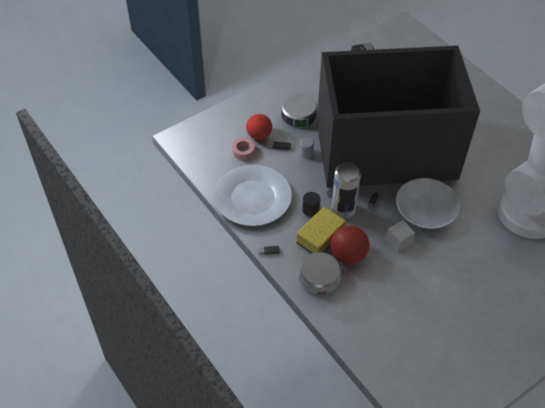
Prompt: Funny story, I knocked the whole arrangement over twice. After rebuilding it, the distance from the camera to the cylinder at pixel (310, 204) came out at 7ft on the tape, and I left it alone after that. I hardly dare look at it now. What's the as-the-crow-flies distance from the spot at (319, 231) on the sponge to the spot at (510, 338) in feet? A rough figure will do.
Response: 2ft

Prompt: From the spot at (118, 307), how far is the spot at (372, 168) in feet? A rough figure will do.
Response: 3ft

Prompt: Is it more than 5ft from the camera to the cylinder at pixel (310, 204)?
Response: yes

